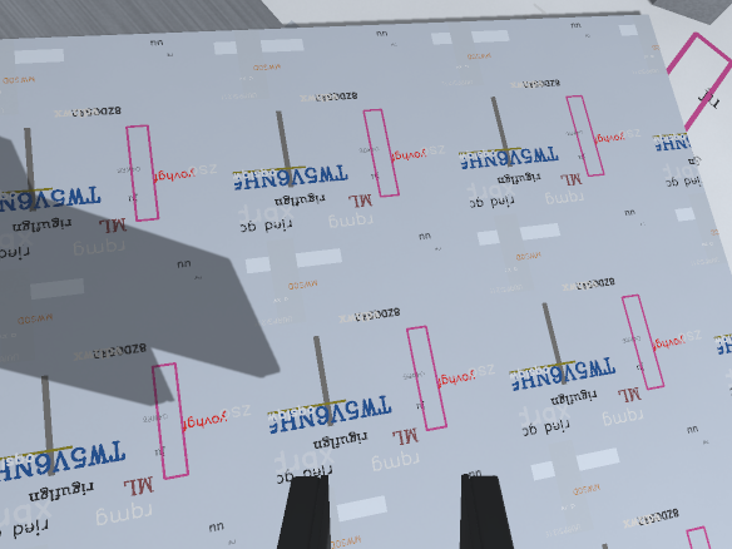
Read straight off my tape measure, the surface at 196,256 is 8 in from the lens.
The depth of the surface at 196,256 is 8 in.
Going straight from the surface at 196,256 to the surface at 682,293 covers 6 in.
